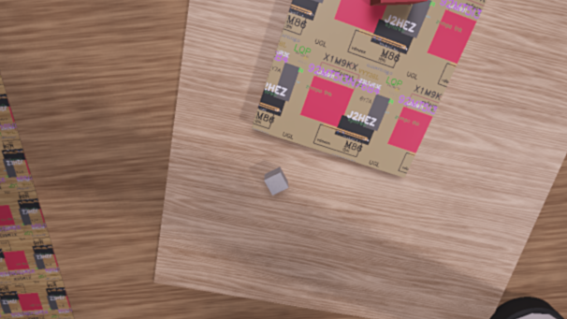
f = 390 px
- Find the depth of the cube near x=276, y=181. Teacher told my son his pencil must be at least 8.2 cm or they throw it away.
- The depth at the cube near x=276, y=181 is 38.8 cm.
